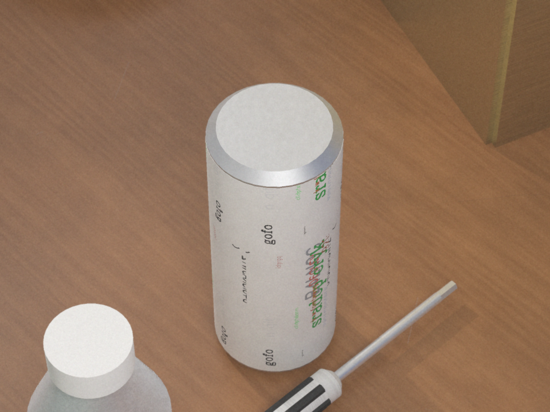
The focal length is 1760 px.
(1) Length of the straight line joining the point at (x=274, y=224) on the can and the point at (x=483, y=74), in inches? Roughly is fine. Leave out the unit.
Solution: 7
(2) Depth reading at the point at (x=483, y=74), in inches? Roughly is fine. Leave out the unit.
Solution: 32
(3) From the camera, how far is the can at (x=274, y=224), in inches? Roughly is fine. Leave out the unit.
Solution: 27
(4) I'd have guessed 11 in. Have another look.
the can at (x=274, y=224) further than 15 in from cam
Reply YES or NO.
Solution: YES
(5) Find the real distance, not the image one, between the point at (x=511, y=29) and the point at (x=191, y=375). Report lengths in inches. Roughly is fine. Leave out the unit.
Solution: 8
